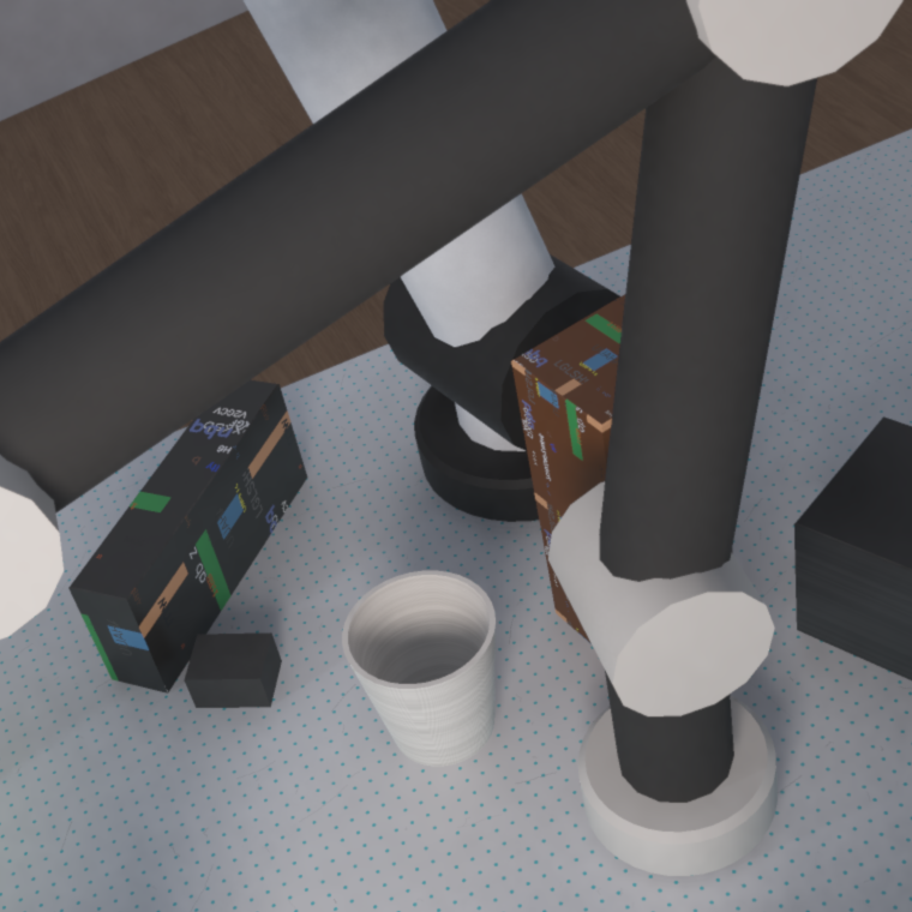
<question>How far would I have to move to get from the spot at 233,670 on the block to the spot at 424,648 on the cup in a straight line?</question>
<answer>Roughly 108 mm.</answer>
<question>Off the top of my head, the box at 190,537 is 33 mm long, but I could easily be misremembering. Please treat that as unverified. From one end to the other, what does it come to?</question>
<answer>Roughly 194 mm.</answer>
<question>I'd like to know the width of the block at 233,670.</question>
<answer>Roughly 50 mm.</answer>
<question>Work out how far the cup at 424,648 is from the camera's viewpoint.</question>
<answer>Roughly 864 mm.</answer>
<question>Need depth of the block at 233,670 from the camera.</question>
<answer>Roughly 883 mm.</answer>
